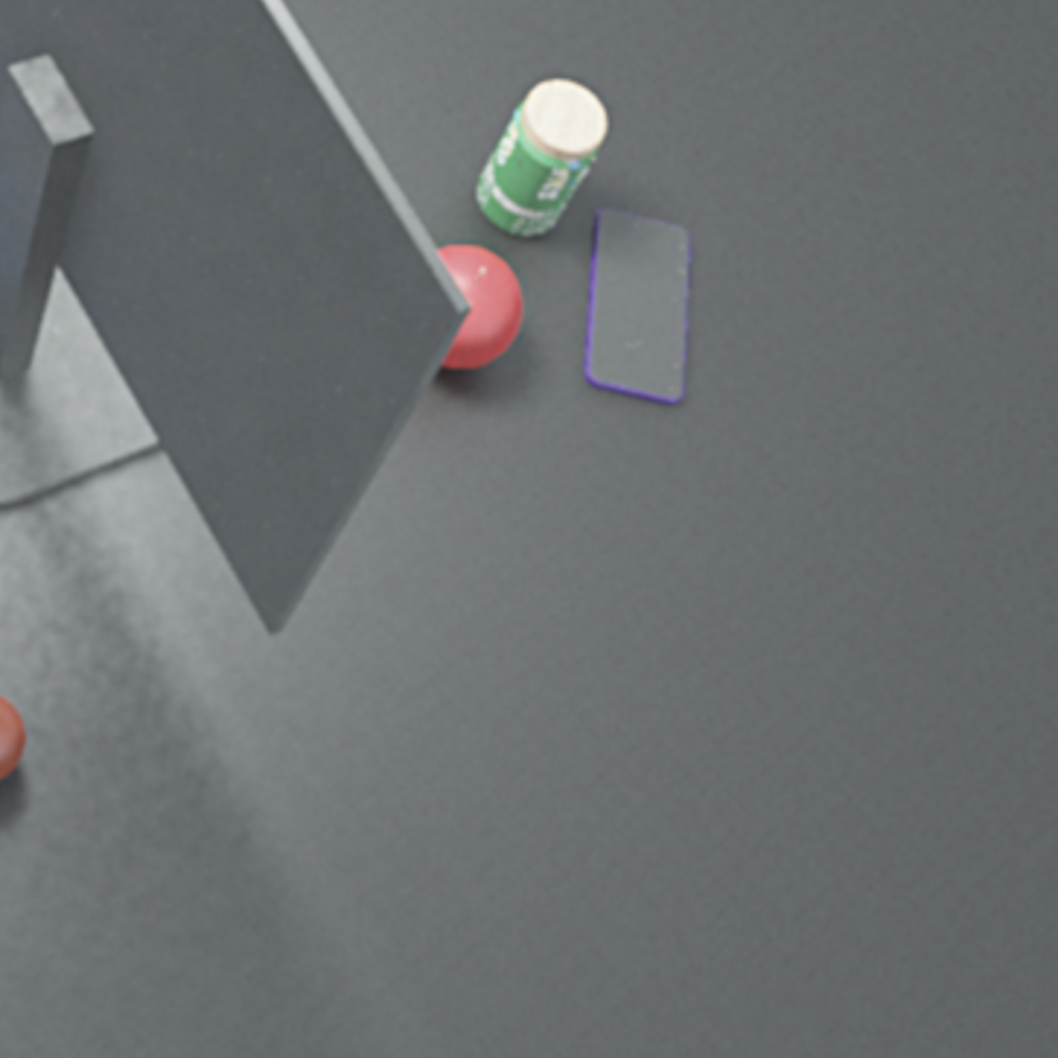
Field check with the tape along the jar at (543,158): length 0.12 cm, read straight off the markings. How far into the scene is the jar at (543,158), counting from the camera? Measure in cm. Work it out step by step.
0.12 cm can't be right, so I'll go by the picture.
Actual size: about 11.6 cm
Edge pixels: (500, 226), (581, 91)
Size in the image = sqrt((581 - 500)^2 + (226 - 91)^2) = 157 px
Focal length: about 2190 px
Depth = focal length * actual size / size in the image = 2190 * 11.6 / 157 = 161.8 cm
